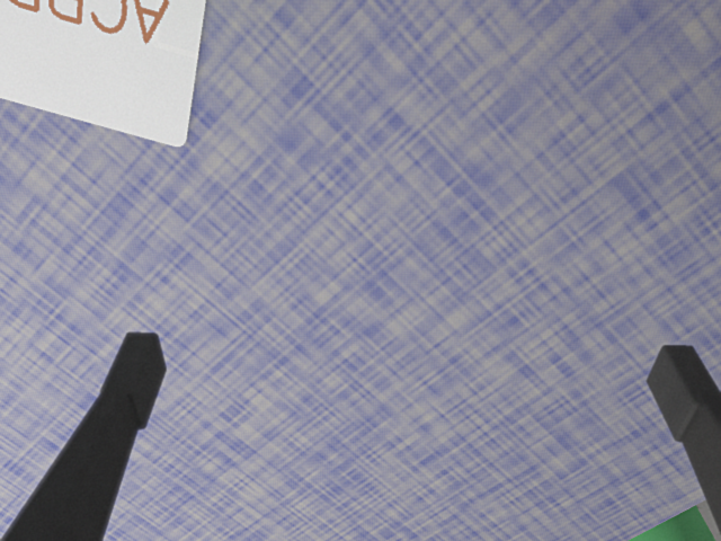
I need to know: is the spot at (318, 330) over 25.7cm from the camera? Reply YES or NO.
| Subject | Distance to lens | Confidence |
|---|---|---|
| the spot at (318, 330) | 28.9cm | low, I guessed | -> NO
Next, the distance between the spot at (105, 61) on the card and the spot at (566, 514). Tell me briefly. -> Close to 24.1cm.
